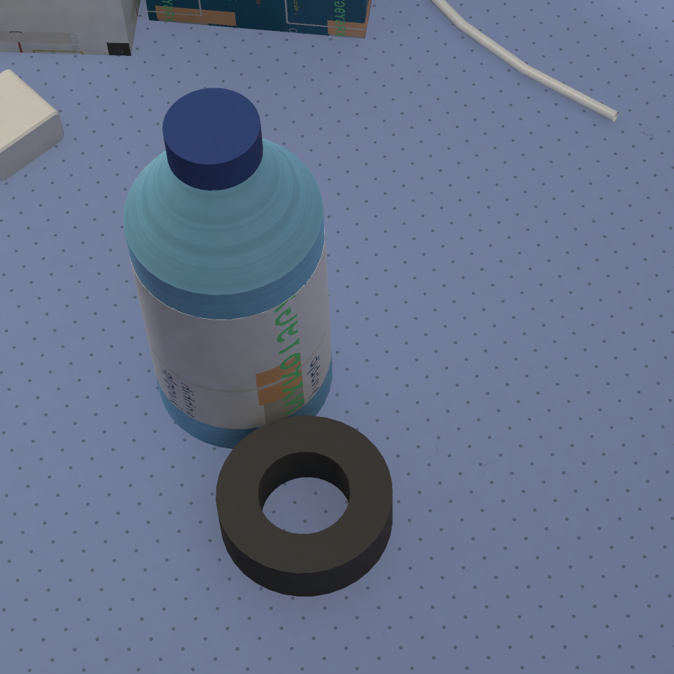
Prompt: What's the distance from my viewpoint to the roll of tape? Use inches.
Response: ~24.1 inches.

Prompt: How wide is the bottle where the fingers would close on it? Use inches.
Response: ~2.5 inches.

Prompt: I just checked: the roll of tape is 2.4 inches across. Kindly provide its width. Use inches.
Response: 2.4 inches.

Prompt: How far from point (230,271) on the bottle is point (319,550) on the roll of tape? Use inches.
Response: ~4.2 inches.

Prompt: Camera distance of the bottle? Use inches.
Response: ~22.5 inches.

